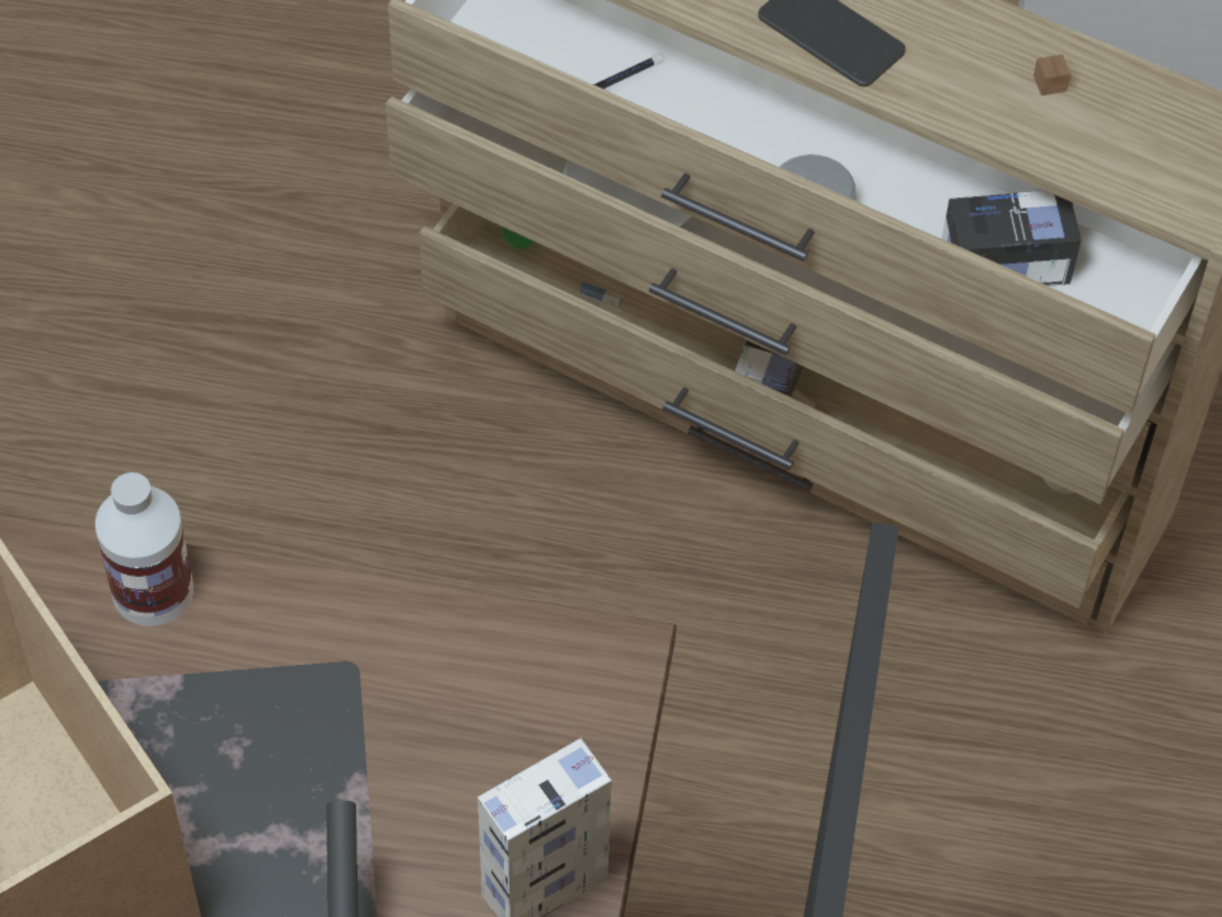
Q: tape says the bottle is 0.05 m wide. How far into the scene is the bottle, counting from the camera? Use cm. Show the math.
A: Actual size = 5.0 cm (your figure)
Opposite edges: (103, 558), (184, 540)
Apparent size = √((184 − 103)² + (558 − 540)²) = 83 px
Focal length ≈ 2960 px
Distance = focal length × actual size ÷ apparent size = 2960 × 5.0 ÷ 83 = 178.3 cm
